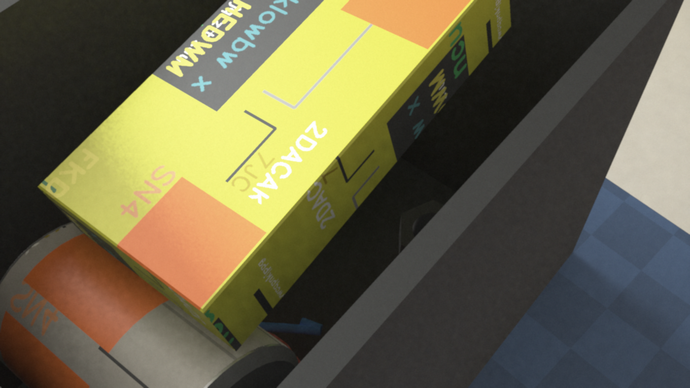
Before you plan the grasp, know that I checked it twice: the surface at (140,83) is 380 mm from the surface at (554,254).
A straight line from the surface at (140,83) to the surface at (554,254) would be 380 mm long.
